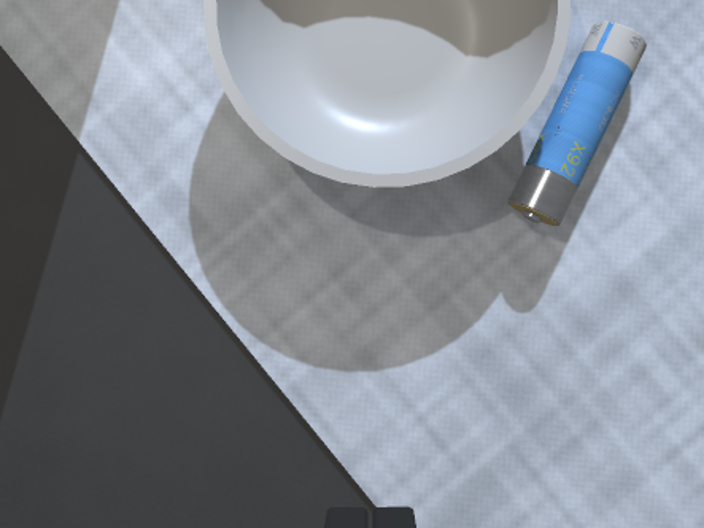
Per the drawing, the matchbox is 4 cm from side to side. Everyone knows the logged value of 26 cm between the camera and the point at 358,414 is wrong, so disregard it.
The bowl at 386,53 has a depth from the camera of 18 cm.
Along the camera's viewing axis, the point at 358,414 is 19 cm out.
